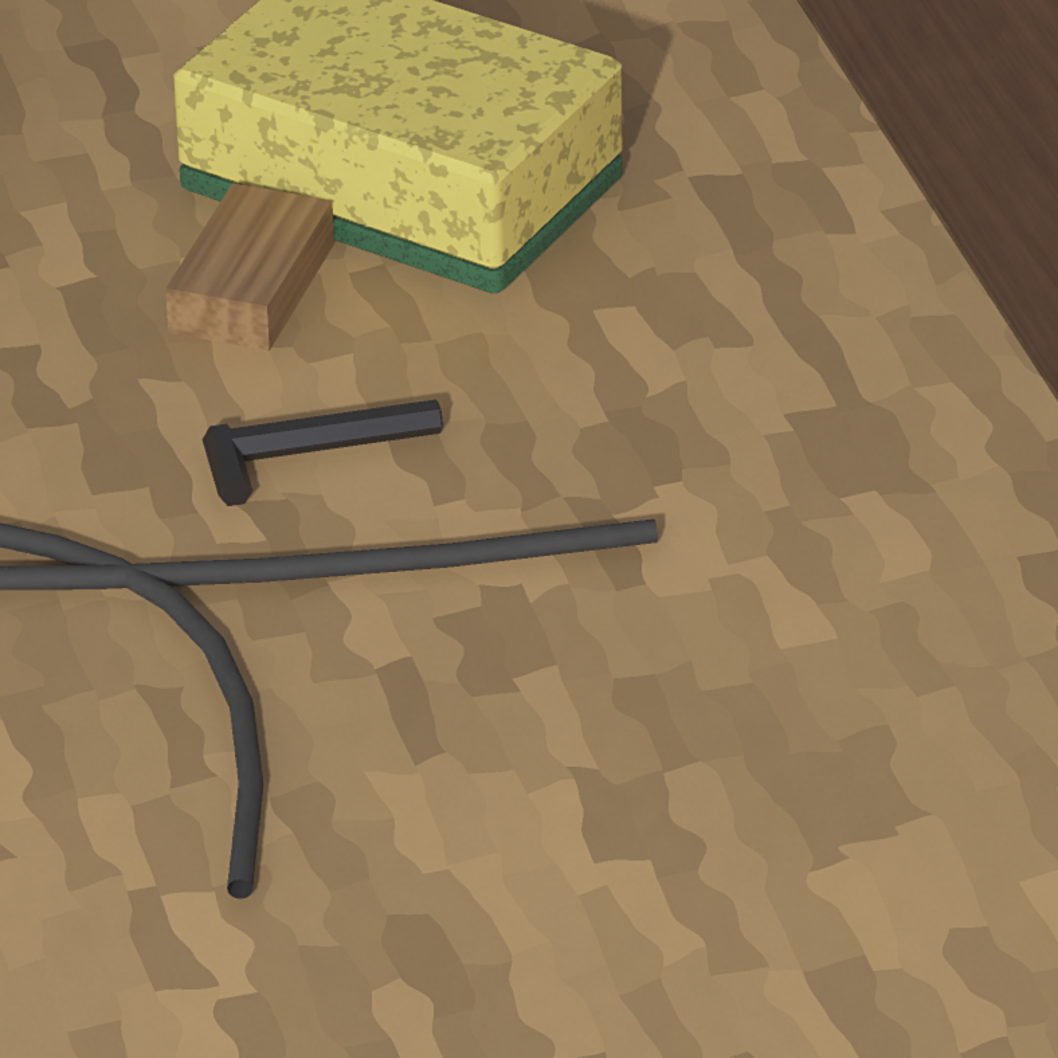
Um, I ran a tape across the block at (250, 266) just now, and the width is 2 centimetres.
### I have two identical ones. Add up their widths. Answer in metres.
0.04 m

